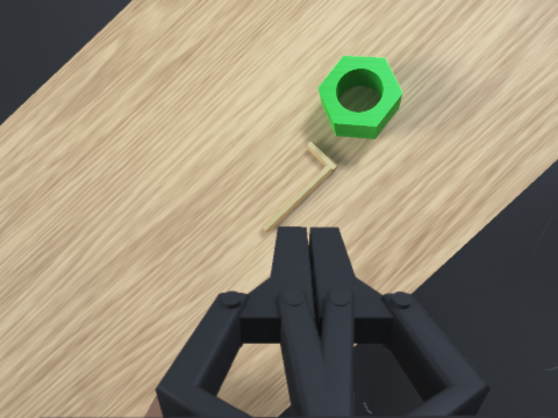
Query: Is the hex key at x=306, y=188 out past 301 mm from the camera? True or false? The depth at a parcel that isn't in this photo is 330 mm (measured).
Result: false
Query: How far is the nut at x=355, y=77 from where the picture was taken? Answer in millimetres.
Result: around 227 mm
